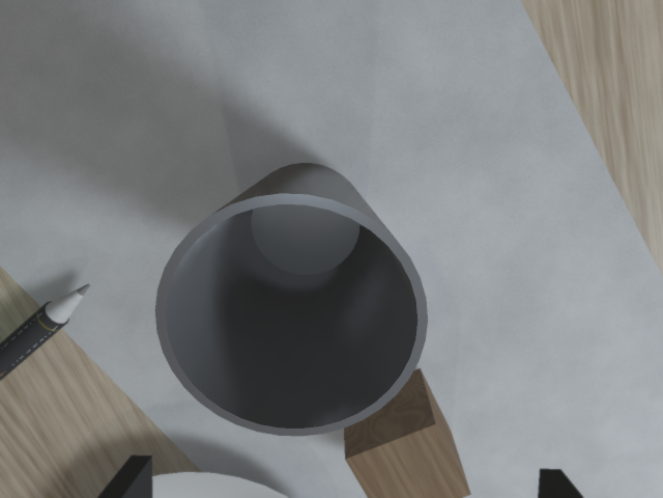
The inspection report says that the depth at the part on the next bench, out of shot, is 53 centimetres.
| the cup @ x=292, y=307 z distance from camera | 23.3 centimetres |
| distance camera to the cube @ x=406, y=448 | 24.5 centimetres |
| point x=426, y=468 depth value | 24.9 centimetres |
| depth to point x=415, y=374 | 27.9 centimetres |
